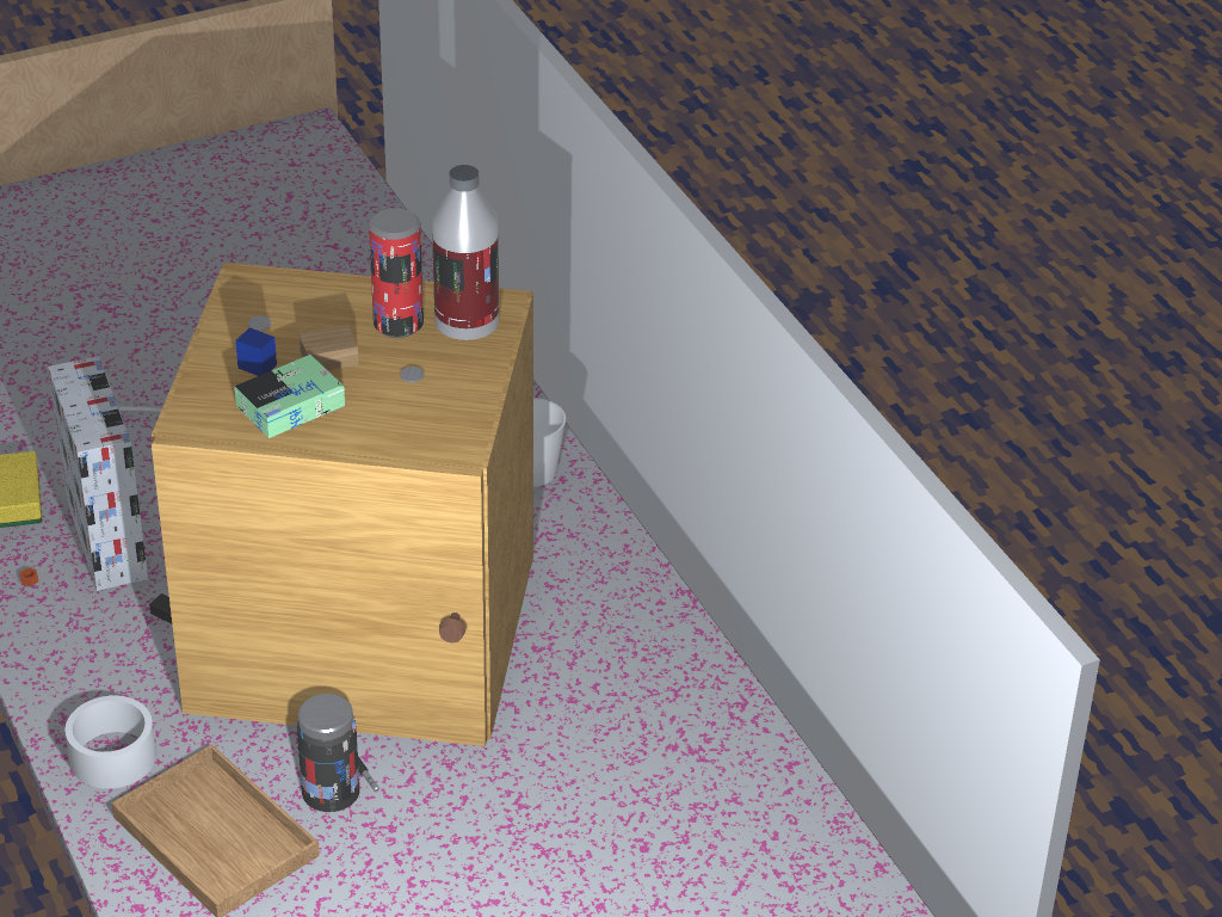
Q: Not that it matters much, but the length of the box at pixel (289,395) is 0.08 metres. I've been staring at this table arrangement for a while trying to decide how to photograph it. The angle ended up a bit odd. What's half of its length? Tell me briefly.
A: That comes to 0.04 metres.
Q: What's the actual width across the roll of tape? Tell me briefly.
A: 0.07 metres wide.
